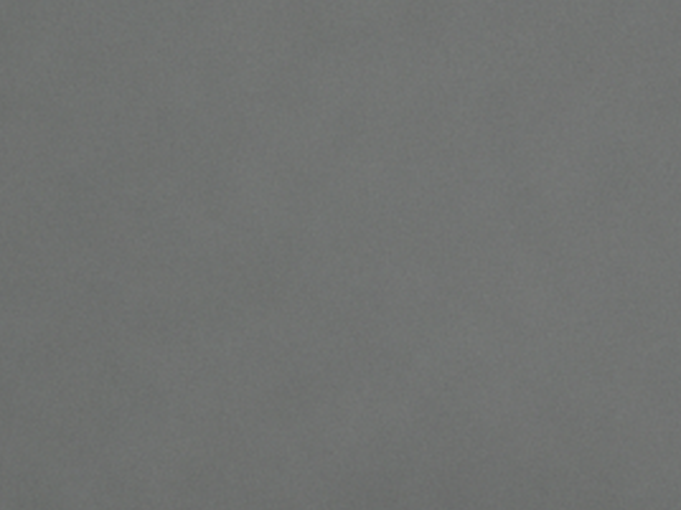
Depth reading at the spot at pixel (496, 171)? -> Roughly 0.197 metres.
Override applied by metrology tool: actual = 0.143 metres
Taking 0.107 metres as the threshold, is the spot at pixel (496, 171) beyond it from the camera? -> yes
